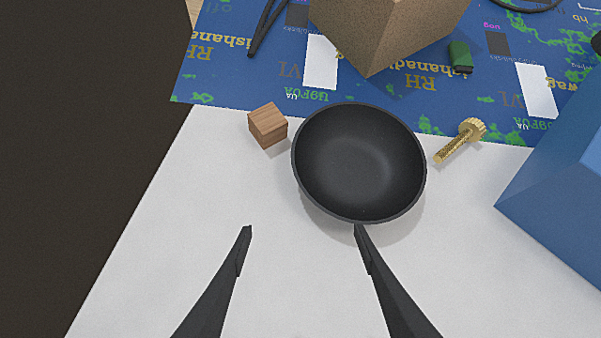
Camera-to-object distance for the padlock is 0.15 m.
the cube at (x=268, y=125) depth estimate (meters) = 0.284
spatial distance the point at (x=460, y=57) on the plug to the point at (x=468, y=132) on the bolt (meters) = 0.109
